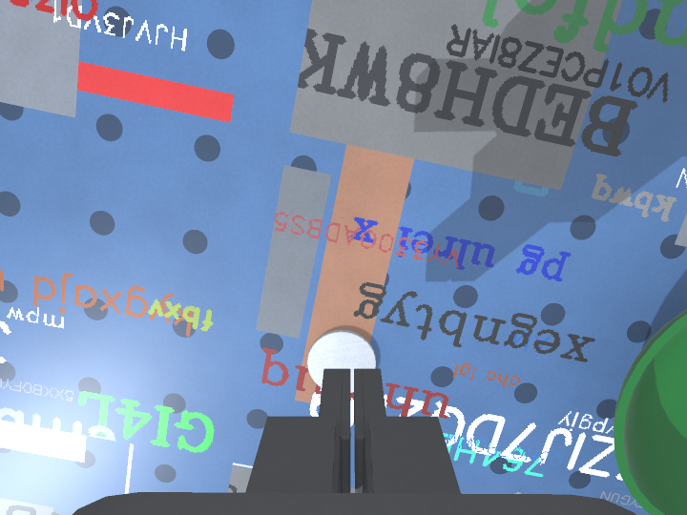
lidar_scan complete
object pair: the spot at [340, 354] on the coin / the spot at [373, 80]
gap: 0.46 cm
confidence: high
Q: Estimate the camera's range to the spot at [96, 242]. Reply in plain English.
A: Roughly 15.3 cm.
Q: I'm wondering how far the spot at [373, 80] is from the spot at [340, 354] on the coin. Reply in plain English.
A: That 0.46 cm doesn't fit this picture. I'd estimate 9 cm.
